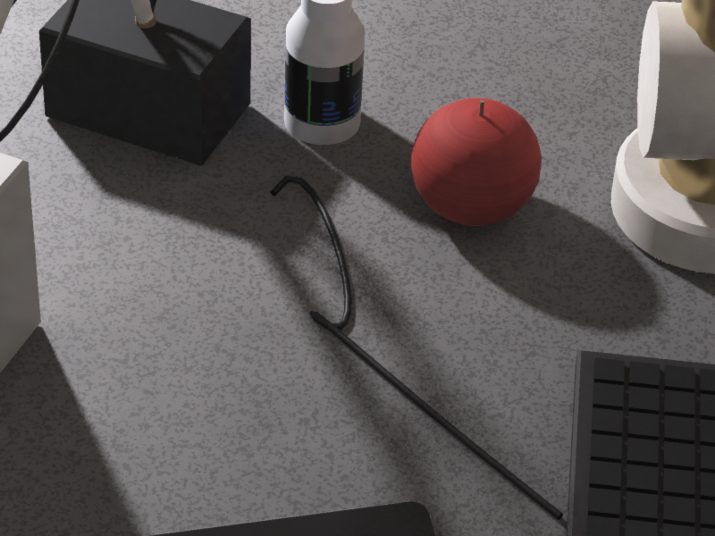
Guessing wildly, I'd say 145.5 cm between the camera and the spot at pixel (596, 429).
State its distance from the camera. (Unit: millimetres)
1168 mm
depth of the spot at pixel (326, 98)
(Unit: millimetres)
1334 mm
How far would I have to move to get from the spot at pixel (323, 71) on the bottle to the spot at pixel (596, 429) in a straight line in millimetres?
291 mm
